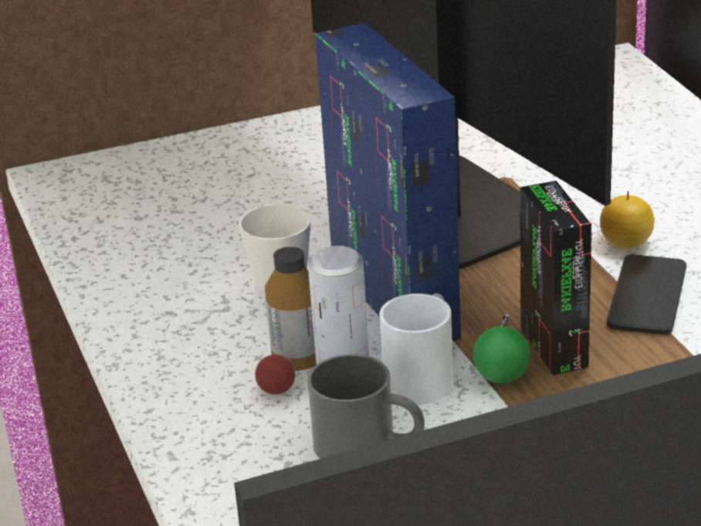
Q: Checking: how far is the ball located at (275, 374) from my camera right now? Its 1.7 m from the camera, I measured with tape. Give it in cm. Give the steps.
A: Depth ~ 170.0 cm (your figure)
So the depth is 170.0 cm.
